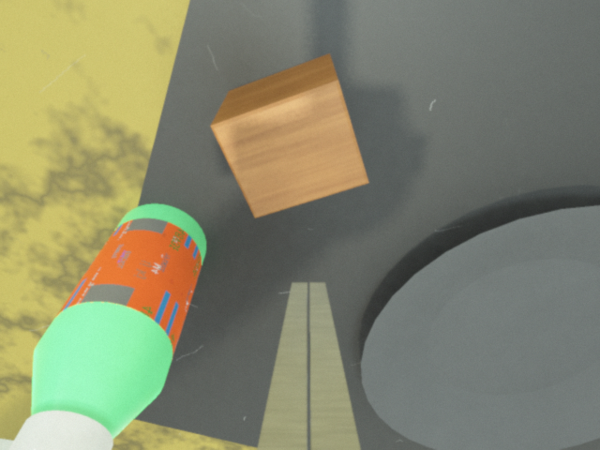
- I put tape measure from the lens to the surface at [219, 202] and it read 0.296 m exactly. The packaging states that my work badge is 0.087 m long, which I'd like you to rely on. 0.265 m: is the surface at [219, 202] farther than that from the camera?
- Yes.
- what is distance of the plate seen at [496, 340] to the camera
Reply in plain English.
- Relative to the camera, the plate seen at [496, 340] sits at a depth of 0.364 m.
